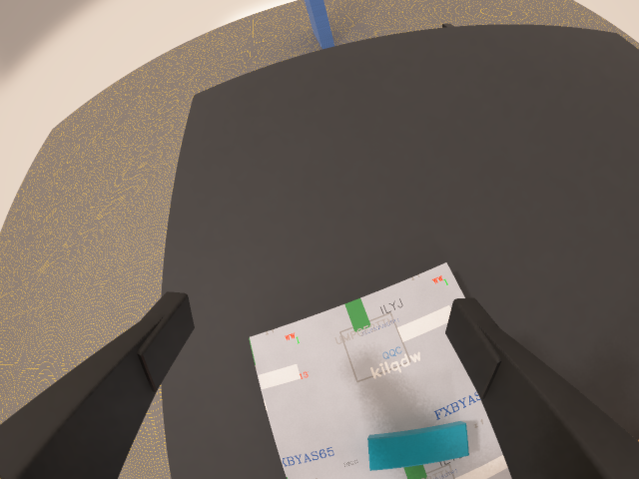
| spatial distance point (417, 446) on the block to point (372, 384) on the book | 0.044 meters. |
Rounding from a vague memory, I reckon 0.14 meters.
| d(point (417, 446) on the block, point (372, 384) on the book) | 0.044 meters. |
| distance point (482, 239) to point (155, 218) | 1.779 meters. |
